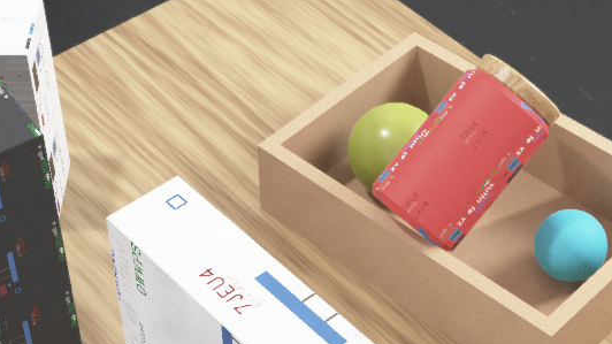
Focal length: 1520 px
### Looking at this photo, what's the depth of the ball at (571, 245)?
about 119.6 centimeters

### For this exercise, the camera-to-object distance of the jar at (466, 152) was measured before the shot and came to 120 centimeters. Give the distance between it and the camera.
120 centimeters

